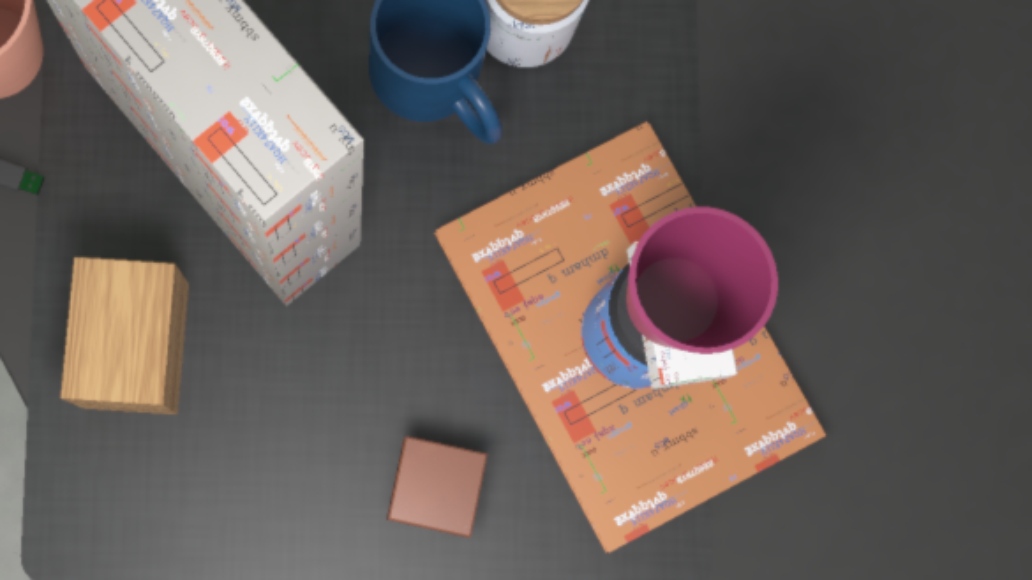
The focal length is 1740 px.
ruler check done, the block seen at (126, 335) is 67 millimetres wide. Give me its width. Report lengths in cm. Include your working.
Physical size = 6.7 cm (from the question)
So the width is 6.7 cm.
